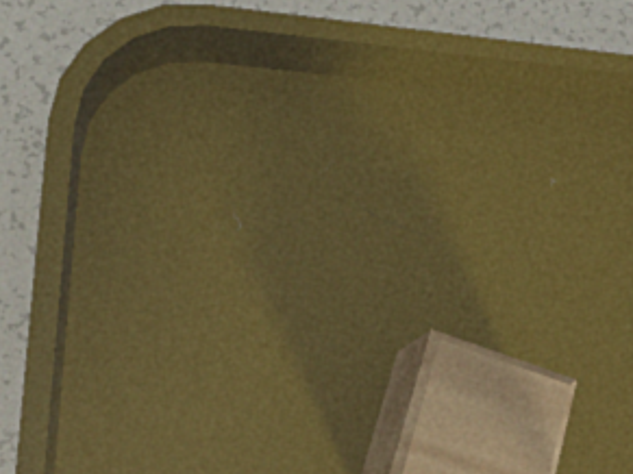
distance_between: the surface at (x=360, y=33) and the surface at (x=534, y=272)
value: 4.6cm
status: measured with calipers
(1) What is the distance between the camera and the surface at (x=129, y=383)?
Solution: 13.4cm
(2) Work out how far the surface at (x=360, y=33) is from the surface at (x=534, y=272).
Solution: 4.6cm
